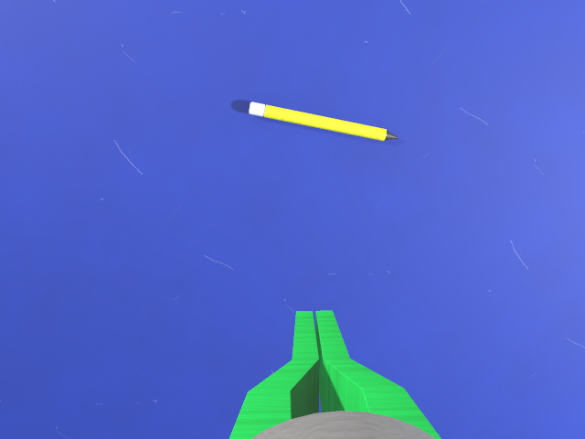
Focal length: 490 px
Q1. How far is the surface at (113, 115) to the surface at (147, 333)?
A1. Approx. 190 millimetres

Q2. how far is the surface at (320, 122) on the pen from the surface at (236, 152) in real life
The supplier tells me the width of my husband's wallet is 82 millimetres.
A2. Approx. 72 millimetres

